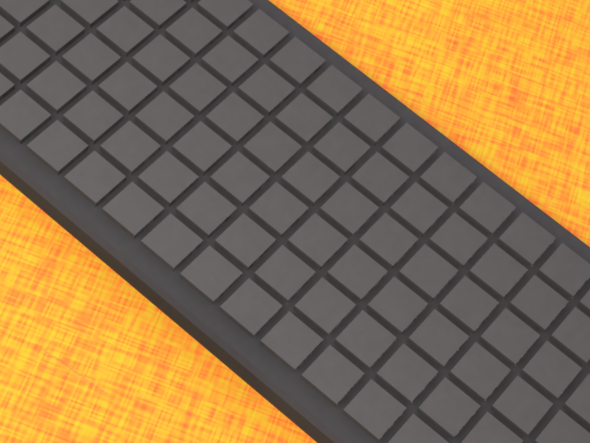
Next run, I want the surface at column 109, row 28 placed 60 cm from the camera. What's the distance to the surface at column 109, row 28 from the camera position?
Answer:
approximately 58 cm
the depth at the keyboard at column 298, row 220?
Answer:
approximately 55 cm
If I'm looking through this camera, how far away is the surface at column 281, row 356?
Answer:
approximately 52 cm
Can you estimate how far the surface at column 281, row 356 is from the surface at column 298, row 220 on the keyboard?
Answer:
approximately 6 cm
